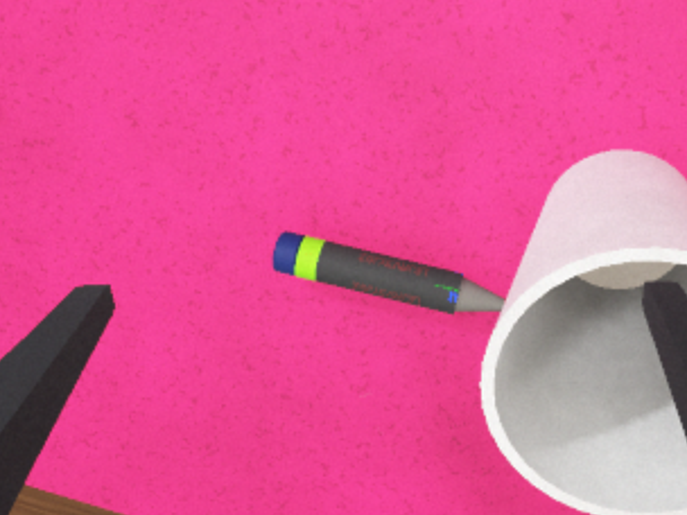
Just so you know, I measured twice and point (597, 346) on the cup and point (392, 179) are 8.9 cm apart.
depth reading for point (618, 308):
26 cm
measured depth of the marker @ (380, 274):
27.9 cm
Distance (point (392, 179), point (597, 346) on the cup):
8.9 cm
